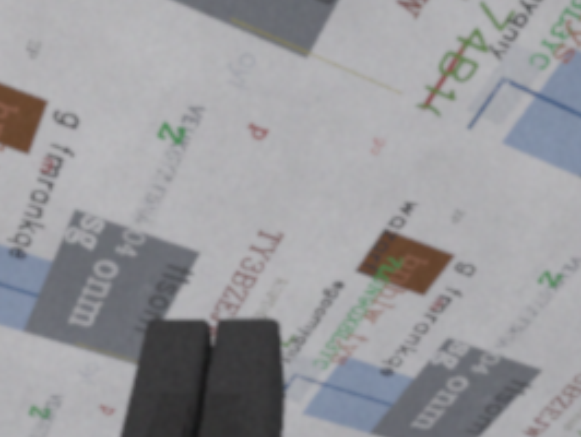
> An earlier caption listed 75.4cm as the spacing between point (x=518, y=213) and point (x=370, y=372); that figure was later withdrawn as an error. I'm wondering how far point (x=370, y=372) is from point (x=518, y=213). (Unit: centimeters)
10.7cm
